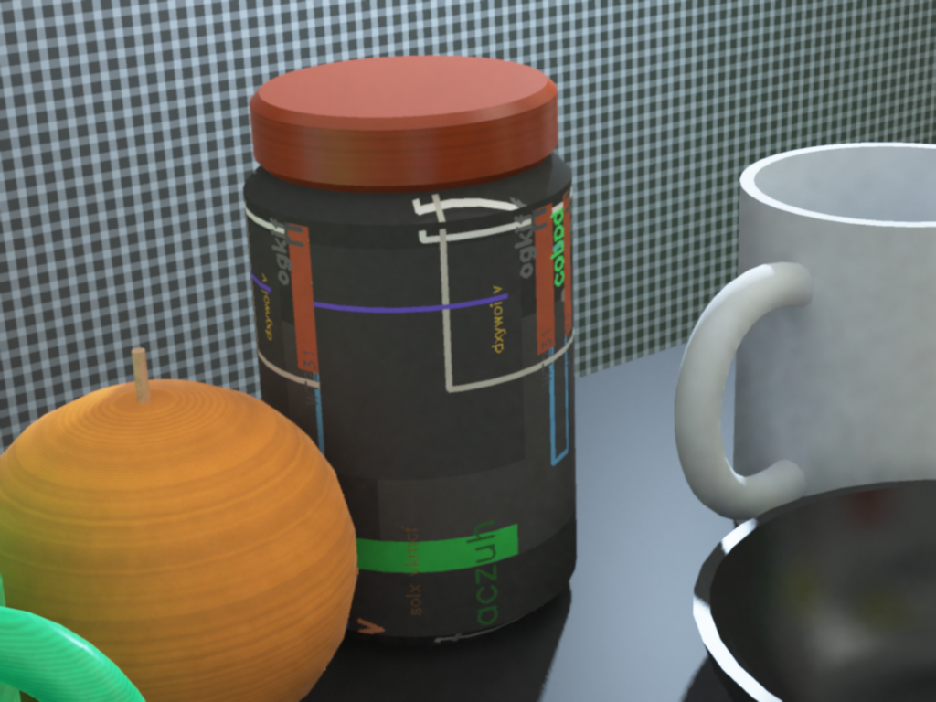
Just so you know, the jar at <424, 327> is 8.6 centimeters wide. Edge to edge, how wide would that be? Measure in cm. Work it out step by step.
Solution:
Actual size ~ 8.6 cm (your figure)
Answer: 8.6 cm
